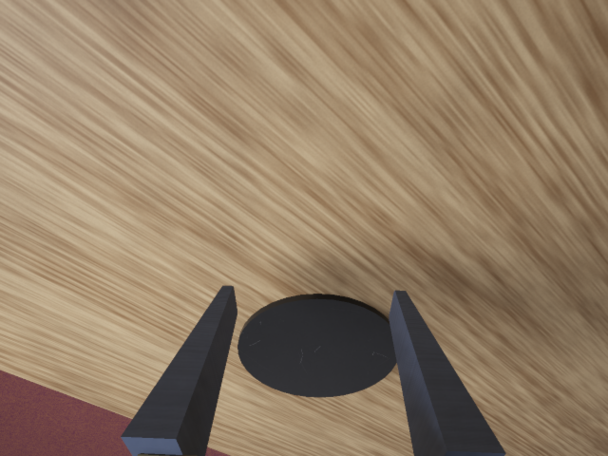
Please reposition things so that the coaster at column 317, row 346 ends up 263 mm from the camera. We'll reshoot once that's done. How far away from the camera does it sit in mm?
203

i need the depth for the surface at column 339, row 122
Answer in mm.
129

